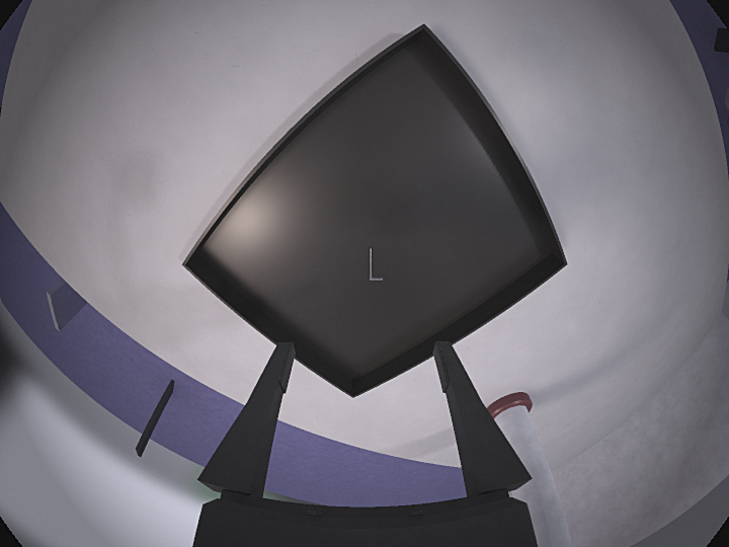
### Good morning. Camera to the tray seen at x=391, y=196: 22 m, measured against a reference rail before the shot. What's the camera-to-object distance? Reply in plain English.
Roughly 22.4 cm. The 22 m figure must have the wrong number or unit.

